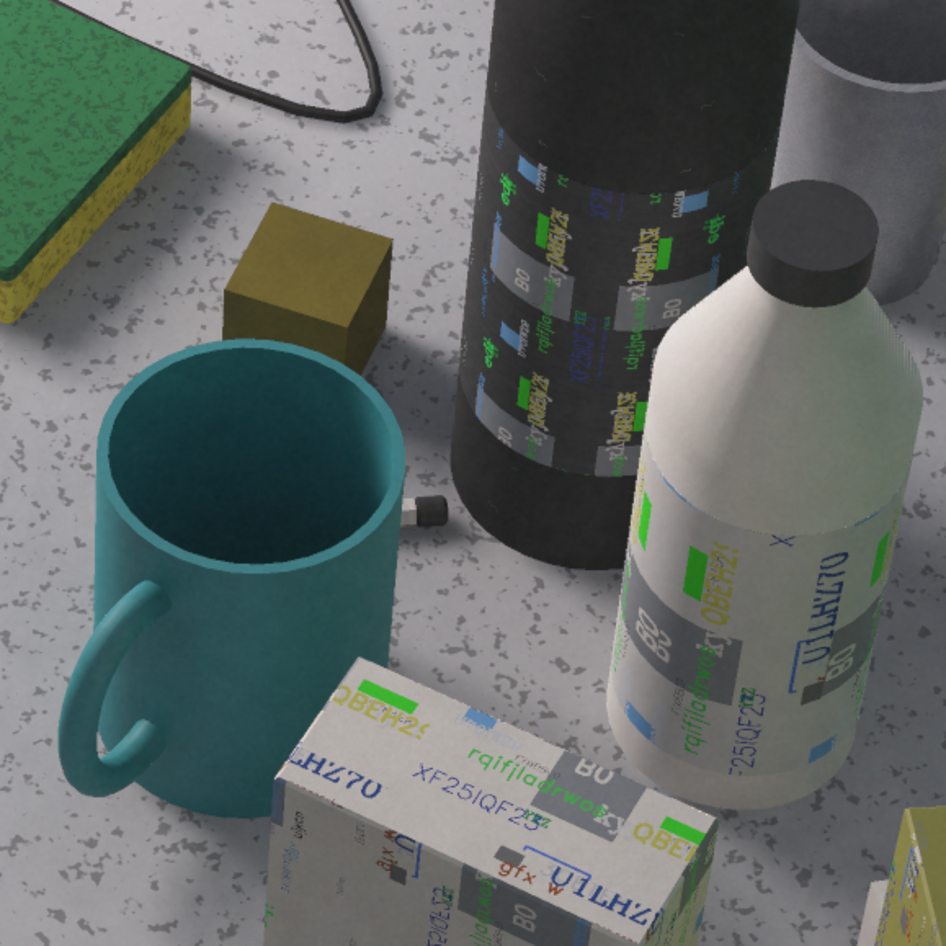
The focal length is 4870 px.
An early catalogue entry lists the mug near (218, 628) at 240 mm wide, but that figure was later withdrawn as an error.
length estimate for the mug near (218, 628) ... 127 mm
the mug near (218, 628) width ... 77 mm
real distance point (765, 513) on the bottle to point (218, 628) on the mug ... 139 mm
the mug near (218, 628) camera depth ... 1227 mm
